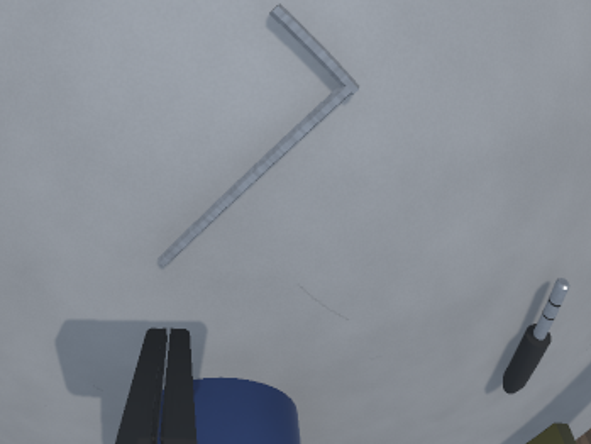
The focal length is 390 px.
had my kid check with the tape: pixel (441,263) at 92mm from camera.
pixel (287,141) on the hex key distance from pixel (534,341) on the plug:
104mm
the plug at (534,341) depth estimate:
108mm
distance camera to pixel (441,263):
92mm
